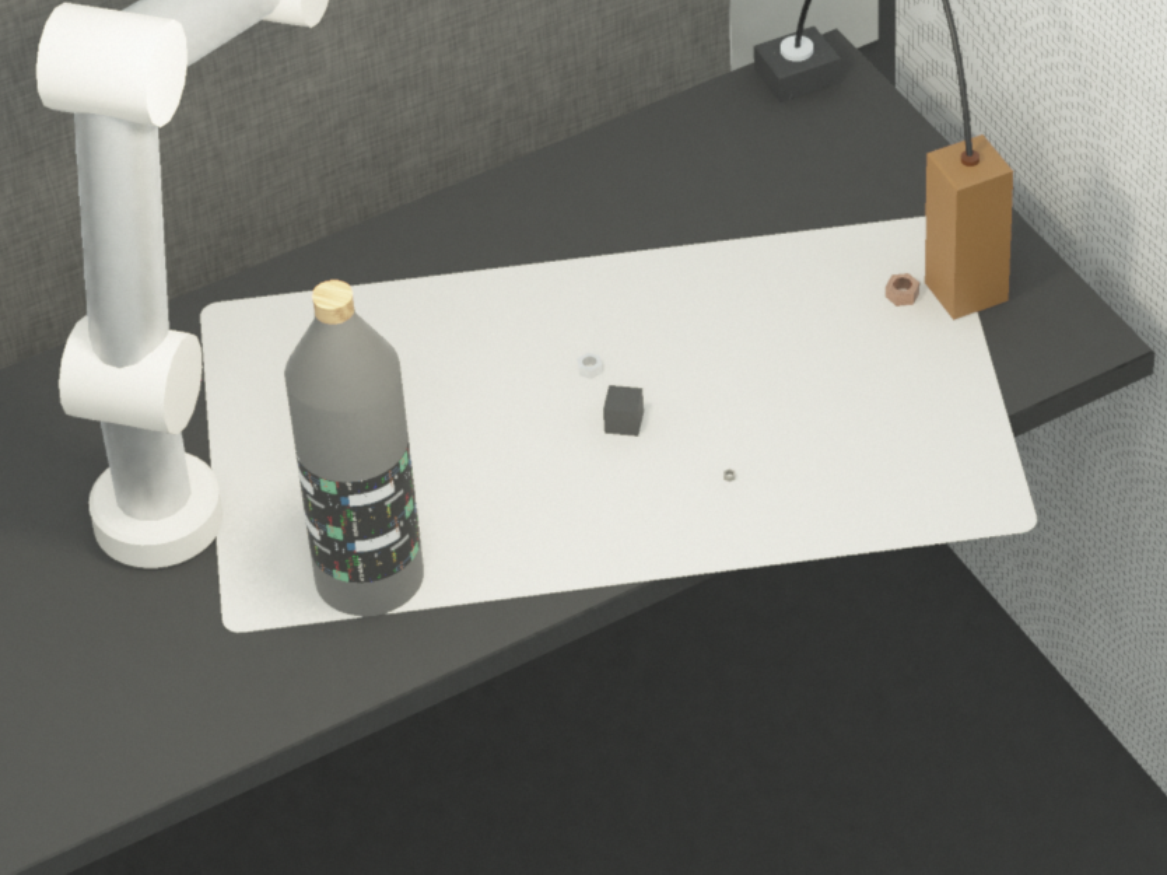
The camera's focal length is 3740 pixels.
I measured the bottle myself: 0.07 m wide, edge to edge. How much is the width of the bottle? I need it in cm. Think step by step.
Real span = 7.0 cm (as stated)
There's nothing to calculate: the width is 7.0 cm.
